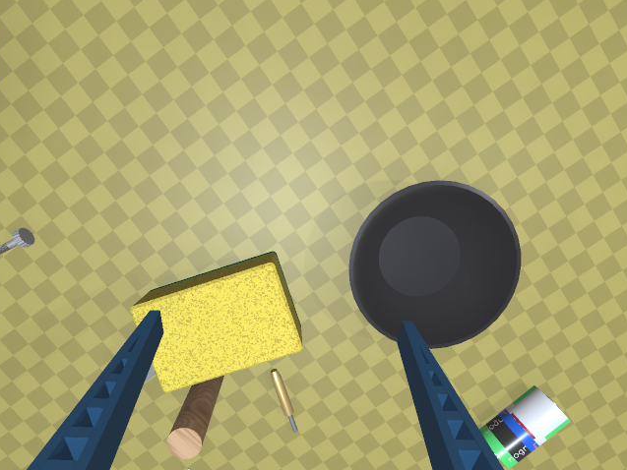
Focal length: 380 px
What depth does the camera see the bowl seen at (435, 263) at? ~306 mm.
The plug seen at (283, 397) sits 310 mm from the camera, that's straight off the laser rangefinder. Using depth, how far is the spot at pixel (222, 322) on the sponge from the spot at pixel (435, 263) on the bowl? ~167 mm.
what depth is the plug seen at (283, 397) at 310 mm.
